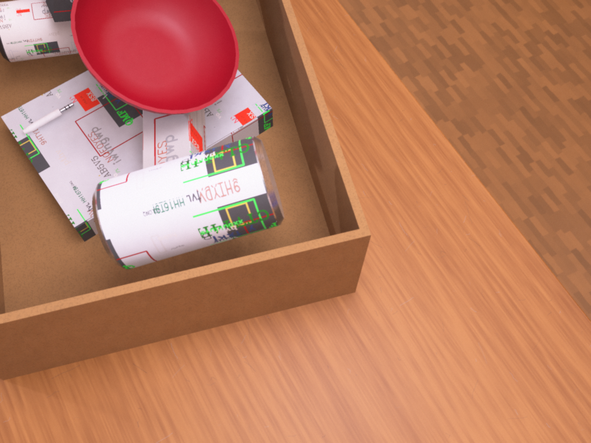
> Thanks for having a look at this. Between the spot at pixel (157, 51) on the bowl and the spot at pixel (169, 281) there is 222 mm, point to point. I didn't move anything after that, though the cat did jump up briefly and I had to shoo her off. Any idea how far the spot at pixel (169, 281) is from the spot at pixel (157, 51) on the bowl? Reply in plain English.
The stated value is 222 mm.
